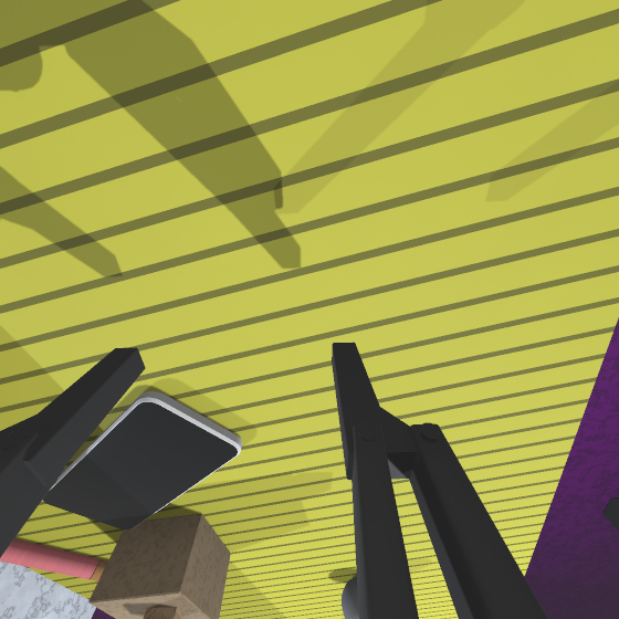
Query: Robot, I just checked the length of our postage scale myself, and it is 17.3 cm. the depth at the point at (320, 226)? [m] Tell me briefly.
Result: Its depth is about 0.12 meters.
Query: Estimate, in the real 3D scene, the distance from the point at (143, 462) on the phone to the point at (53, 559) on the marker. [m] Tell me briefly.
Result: Roughly 0.193 meters in a straight line.
